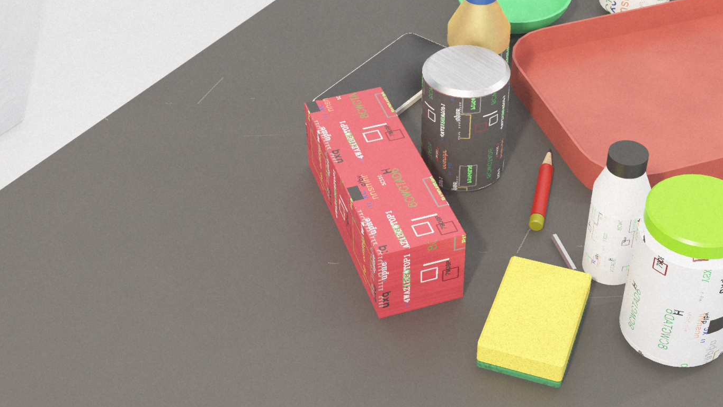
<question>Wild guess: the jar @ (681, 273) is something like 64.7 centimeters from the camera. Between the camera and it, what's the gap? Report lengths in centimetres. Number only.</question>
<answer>79</answer>
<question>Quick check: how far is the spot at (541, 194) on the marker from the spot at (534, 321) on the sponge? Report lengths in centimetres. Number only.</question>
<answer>16.3</answer>
